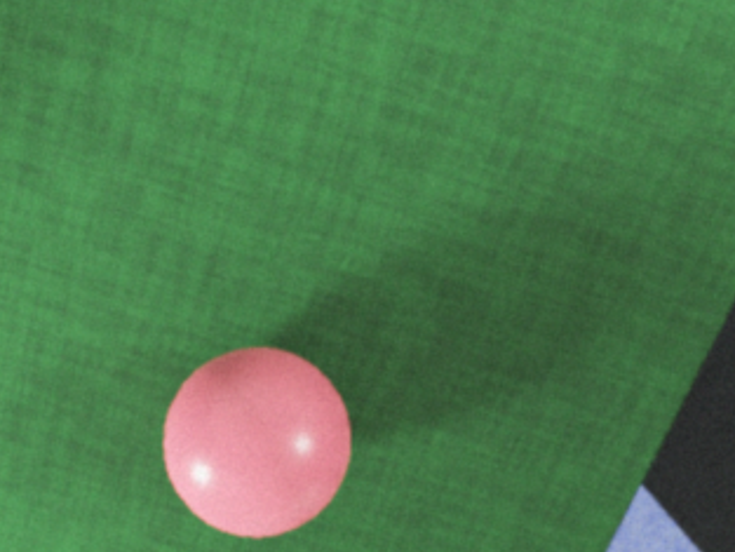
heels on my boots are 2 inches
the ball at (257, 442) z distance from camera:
9 inches.
